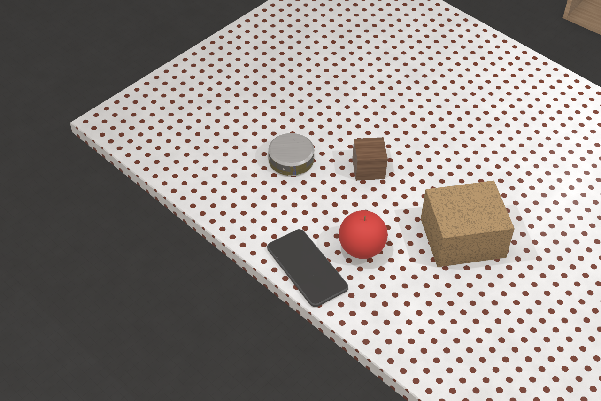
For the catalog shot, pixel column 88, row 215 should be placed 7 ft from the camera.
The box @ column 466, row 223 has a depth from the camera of 5 ft.
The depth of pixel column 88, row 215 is 9 ft.
